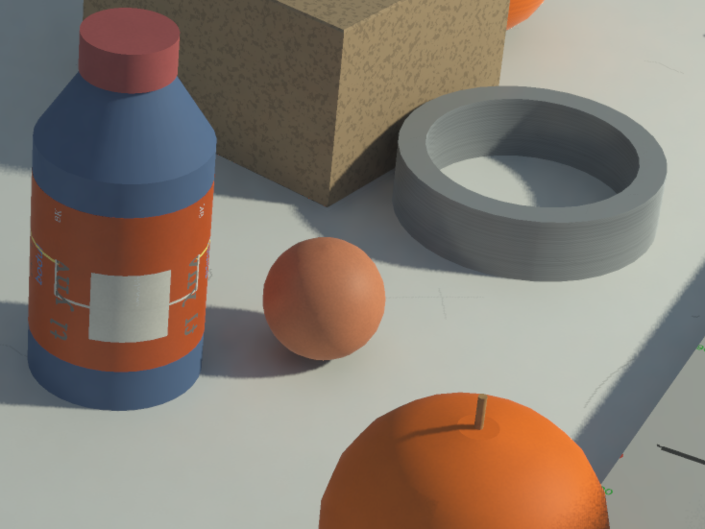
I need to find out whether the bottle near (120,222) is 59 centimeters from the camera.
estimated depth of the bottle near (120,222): 80.4 centimeters
